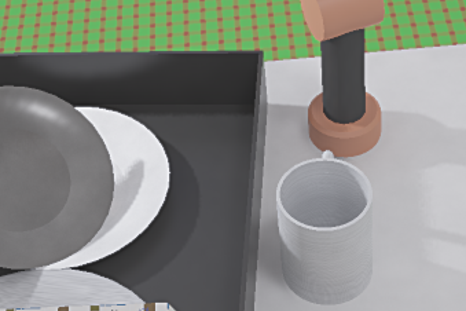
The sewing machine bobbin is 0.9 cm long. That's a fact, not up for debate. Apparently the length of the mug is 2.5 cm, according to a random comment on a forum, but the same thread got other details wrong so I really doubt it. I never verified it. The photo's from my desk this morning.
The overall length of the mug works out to 13.3 cm.
